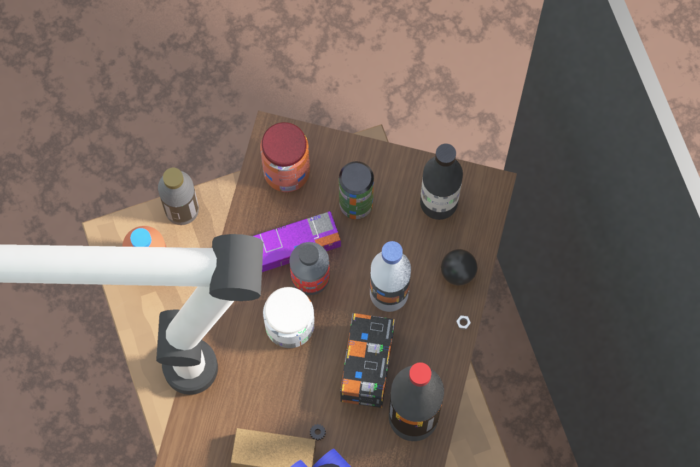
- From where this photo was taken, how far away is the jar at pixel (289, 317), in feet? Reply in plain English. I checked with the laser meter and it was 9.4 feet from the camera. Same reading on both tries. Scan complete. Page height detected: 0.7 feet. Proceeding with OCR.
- The jar at pixel (289, 317) has a depth from the camera of 9.4 feet.
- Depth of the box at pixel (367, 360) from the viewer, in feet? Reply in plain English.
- The distance between the lens and the box at pixel (367, 360) is 9.4 feet.
